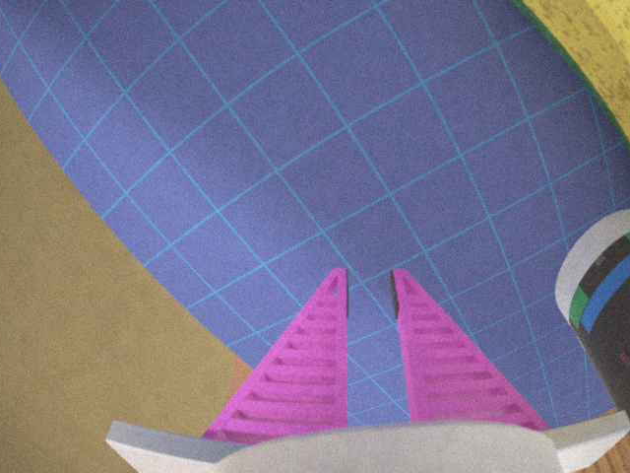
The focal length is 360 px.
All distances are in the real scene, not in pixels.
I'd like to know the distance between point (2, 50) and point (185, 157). They're about 4.1 inches apart.
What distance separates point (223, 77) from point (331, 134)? Around 1.6 inches, point to point.
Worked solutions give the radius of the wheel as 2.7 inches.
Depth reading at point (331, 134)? Somewhere near 4.4 inches.
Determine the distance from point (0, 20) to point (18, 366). They're about 14.7 inches apart.
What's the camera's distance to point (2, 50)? Looks like 3.8 inches.
